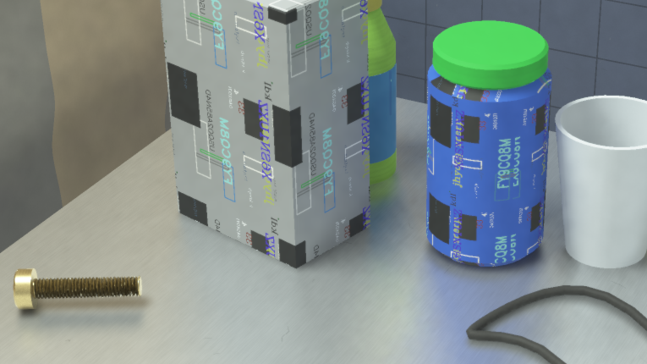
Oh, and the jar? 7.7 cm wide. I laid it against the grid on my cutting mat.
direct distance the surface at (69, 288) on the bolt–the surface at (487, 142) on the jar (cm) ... 27.8
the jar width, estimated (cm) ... 7.7
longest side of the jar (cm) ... 15.9
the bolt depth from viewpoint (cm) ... 99.9
